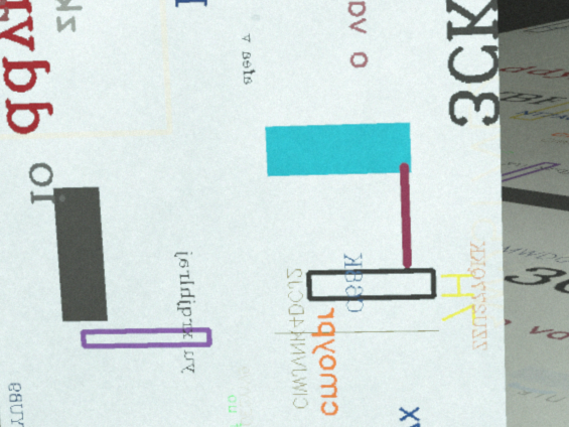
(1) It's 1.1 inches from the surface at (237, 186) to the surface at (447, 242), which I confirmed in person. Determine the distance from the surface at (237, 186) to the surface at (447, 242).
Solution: Between the surface at (237, 186) and the surface at (447, 242), the distance is 1.1 inches.
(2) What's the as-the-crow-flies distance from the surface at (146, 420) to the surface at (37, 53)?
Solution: The straight-line distance between the surface at (146, 420) and the surface at (37, 53) is 2 inches.
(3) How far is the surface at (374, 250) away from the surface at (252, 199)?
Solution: As the crow flies, the surface at (374, 250) to the surface at (252, 199) is 0.7 inches.
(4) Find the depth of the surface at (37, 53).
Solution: The surface at (37, 53) has a depth from the camera of 9.5 inches.
